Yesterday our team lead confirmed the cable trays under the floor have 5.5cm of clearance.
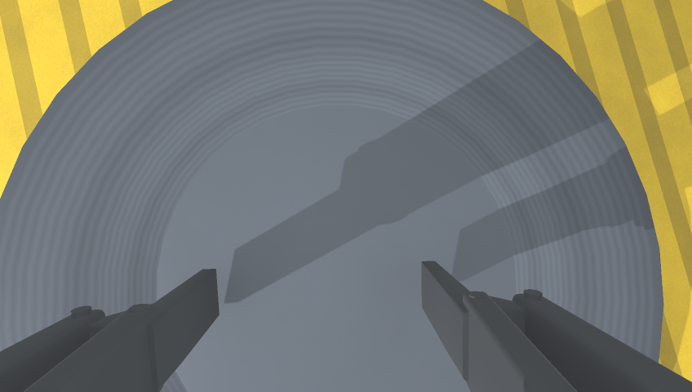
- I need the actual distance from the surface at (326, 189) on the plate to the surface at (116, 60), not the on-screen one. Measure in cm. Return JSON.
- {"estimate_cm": 9.5}
